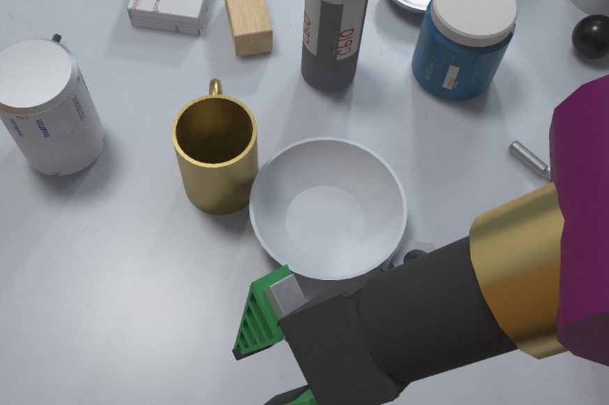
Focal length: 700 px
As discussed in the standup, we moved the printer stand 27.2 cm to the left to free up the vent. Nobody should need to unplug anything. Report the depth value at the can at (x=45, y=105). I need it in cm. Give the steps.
Physical size: about 7.0 cm
Endpoints: (6, 127), (86, 87)
Apparent size = sqrt((86 - 6)^2 + (127 - 87)^2) = 89 px
Depth = focal length * physical size / apparent size = 700 * 7.0 / 89 = 55.1 cm
